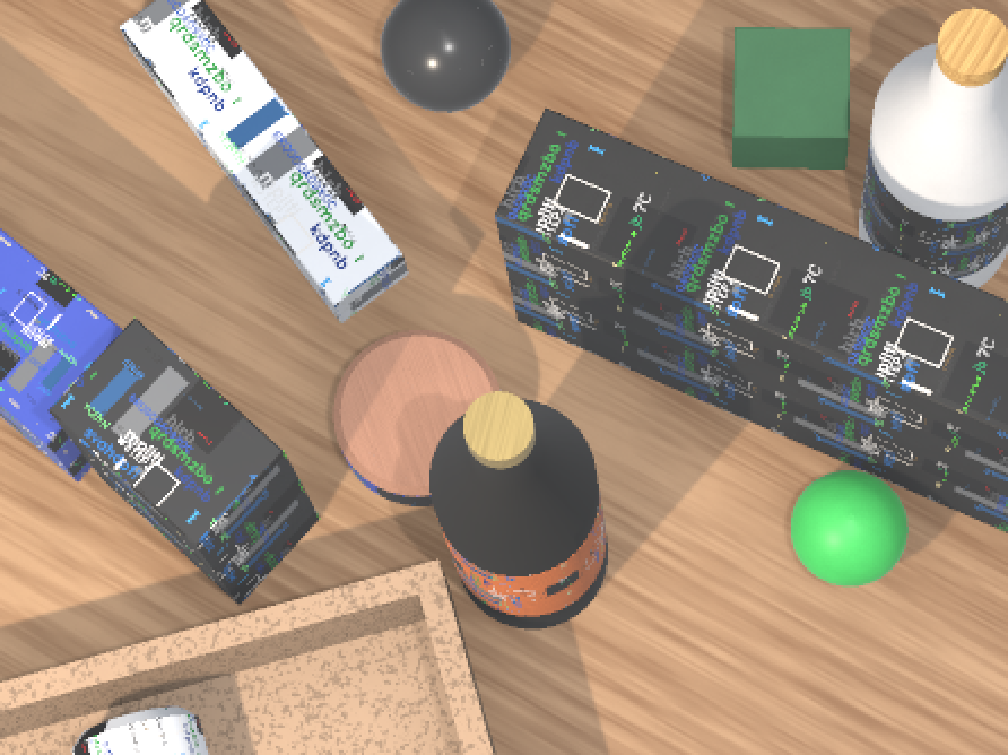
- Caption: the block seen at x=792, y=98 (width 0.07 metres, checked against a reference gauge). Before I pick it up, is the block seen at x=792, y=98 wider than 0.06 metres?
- Yes.
